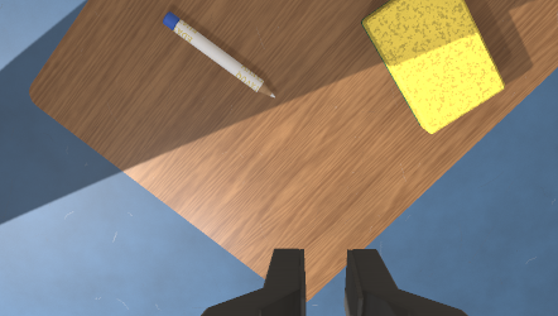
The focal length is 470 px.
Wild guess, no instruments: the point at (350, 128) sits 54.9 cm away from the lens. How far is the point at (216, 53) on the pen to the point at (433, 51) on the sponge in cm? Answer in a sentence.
From the point at (216, 53) on the pen to the point at (433, 51) on the sponge it is 16.6 cm.
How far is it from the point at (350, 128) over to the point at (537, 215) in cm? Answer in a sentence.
In the real scene, the point at (350, 128) and the point at (537, 215) are separated by 19.7 cm, point to point.
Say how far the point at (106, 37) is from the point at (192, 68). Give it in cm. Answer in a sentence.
Measured point to point, the point at (106, 37) and the point at (192, 68) are 7 cm apart.
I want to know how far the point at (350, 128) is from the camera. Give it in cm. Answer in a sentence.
The point at (350, 128) sits 40.7 cm from the camera.
